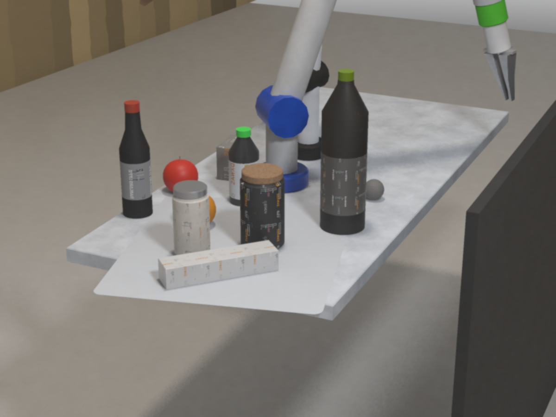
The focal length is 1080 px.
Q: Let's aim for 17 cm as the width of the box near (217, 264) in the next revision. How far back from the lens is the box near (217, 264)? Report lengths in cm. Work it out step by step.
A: True size ≈ 5.7 cm
Edges: (216, 249), (221, 280)
Size in pixels = √((221 − 216)² + (280 − 249)²) = 31 px
Depth = focal length × true size ÷ size in pixels = 1080 × 5.7 ÷ 31 = 198.6 cm
